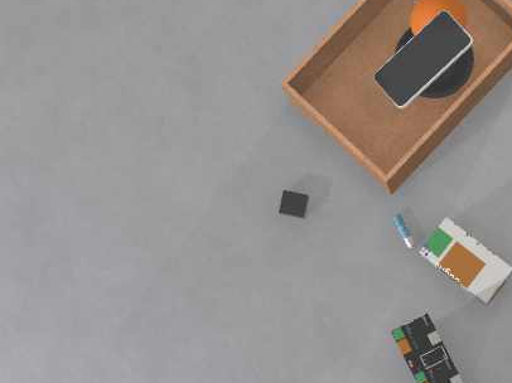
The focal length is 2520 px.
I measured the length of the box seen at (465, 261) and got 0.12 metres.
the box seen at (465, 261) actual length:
0.12 metres.
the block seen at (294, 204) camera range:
3.57 metres.
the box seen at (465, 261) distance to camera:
3.52 metres.
